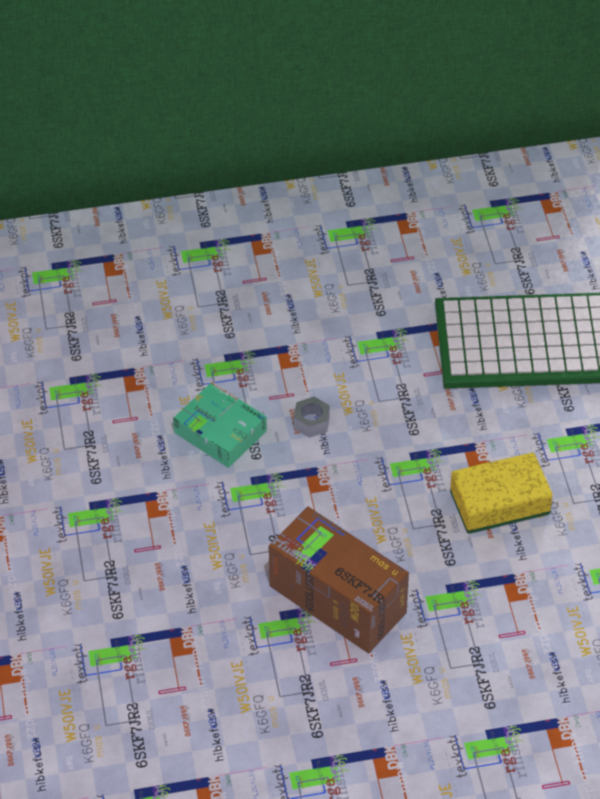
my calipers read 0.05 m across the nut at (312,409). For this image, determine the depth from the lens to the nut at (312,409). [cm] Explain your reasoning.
Real size ≈ 5.0 cm (as stated)
Opposite edges: (294, 417), (329, 417)
Size in pixels = 329 - 294 = 35 px
Focal length ≈ 2190 px
Distance = focal length · real size / size in pixels = 2190 · 5.0 / 35 = 312.9 cm
